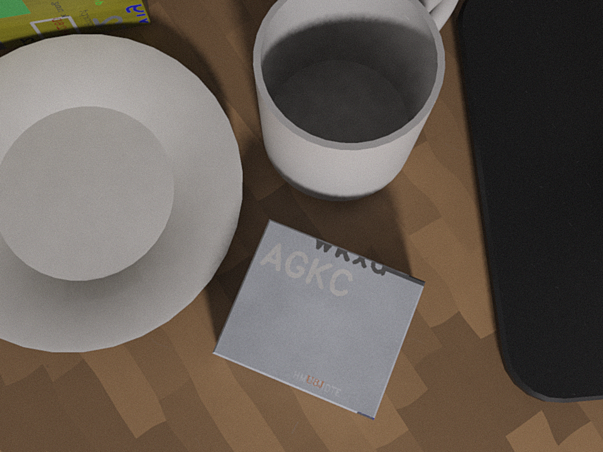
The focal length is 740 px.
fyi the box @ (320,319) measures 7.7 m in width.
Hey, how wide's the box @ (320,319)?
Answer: I think there's been a mix-up: it looks like 7.7 centimetres, not 7.7 m.
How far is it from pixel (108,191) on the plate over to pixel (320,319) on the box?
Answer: ~12.7 centimetres.
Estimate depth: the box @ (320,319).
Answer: ~33.5 centimetres.
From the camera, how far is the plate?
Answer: ~37.3 centimetres.
